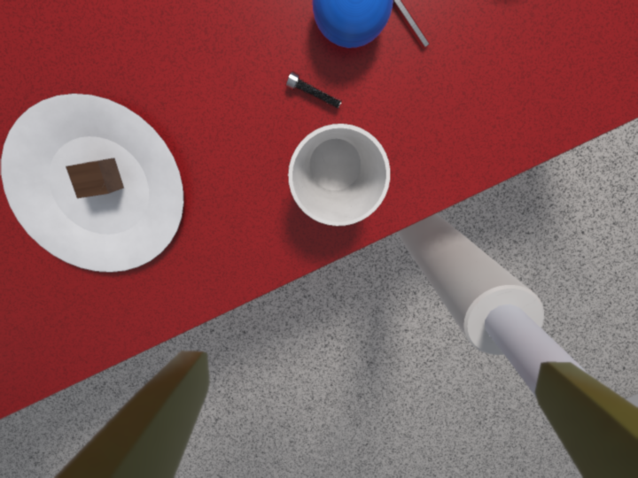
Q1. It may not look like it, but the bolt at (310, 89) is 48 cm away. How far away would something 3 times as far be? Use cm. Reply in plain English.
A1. It works out to 144 cm.

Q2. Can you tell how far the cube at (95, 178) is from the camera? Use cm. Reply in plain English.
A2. The depth is 48.2 cm.

